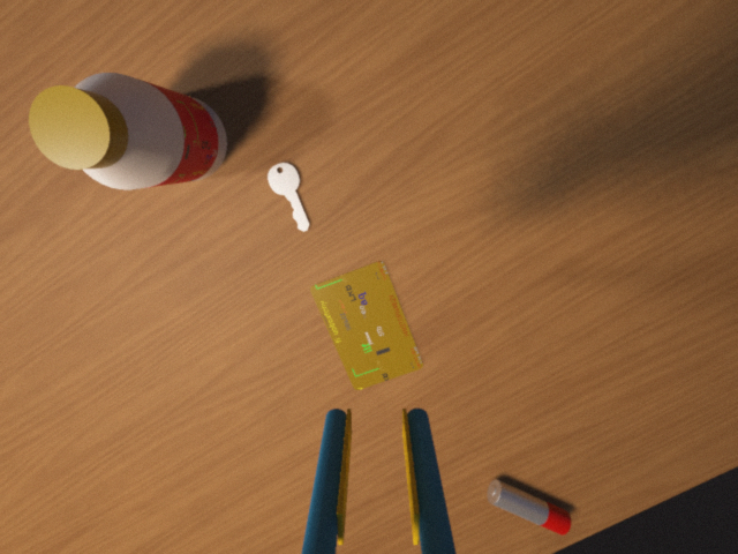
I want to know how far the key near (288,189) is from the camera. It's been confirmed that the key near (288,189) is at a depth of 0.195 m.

The depth is 0.195 m.

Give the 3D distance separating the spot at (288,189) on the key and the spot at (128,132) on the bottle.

It comes to 0.077 m.

